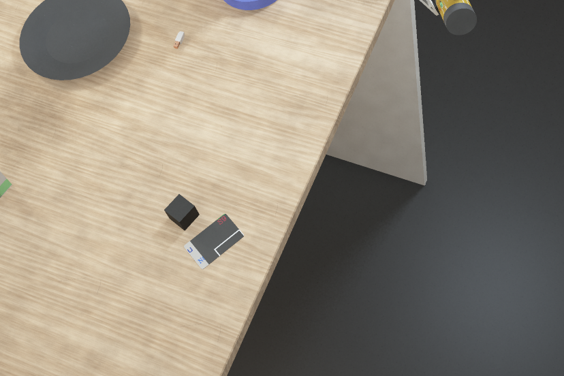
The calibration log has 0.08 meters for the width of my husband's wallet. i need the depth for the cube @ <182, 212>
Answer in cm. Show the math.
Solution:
Actual span: about 4.7 cm
Endpoints: (171, 202), (192, 221)
Span in pixels = sqrt((192 - 171)^2 + (221 - 202)^2) = 28 px
Focal length: about 980 px
Depth = focal length * actual span / span in pixels = 980 * 4.7 / 28 = 164.5 cm
